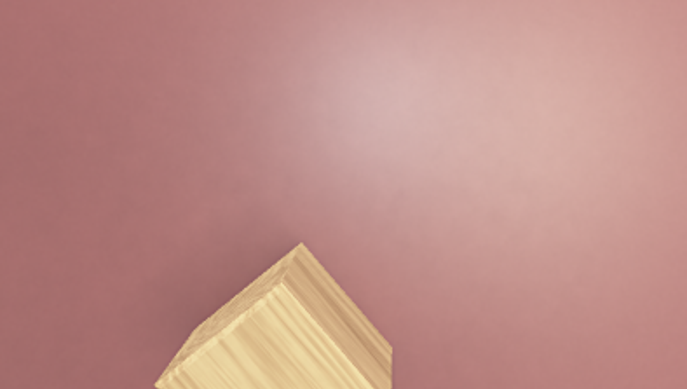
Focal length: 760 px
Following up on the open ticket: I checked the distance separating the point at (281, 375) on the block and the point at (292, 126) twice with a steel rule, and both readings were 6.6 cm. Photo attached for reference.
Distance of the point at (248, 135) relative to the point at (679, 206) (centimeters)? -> 11.9 cm
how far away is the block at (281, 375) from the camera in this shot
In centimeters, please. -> 17.6 cm from the camera.
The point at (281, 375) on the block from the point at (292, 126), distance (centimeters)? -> Using the given value, 6.6 cm.
